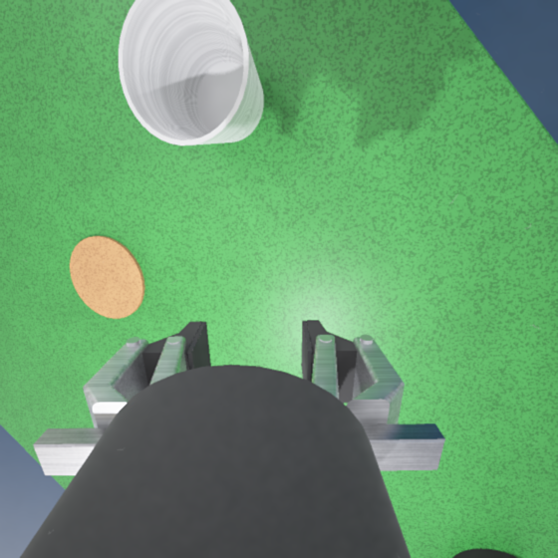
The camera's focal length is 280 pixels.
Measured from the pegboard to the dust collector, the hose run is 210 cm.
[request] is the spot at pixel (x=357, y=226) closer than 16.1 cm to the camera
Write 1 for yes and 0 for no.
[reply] 0
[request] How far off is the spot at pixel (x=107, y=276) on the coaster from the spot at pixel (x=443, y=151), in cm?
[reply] 35.7 cm
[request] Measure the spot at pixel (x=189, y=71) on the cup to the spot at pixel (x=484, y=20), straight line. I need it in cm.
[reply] 80.9 cm
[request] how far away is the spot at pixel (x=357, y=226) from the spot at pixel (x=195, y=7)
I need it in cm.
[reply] 19 cm
